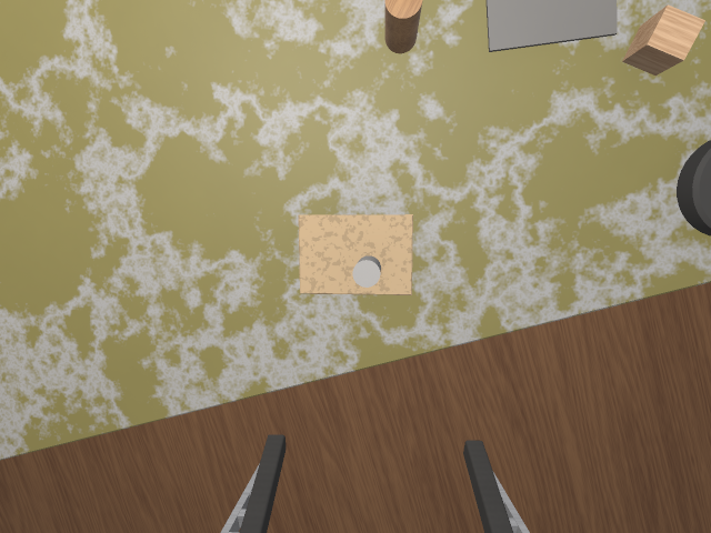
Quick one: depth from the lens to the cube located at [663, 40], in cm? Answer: 28.6 centimetres
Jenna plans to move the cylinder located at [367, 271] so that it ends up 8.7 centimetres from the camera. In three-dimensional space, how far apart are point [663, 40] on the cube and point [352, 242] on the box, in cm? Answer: 28.7 centimetres
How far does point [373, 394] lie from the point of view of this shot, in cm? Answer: 112.6 centimetres
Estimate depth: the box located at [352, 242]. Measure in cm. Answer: 26.8 centimetres
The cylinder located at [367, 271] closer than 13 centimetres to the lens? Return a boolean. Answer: false
